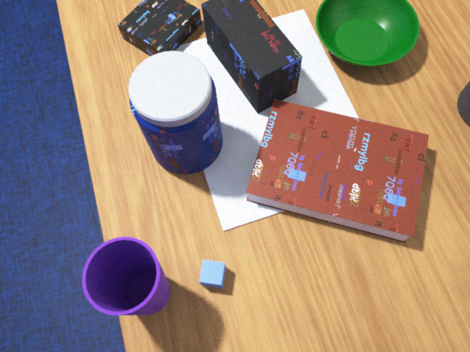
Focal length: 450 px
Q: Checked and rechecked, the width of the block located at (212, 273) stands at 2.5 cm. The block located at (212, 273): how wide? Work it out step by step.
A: True size ≈ 2.5 cm (your figure)
Answer: 2.5 cm
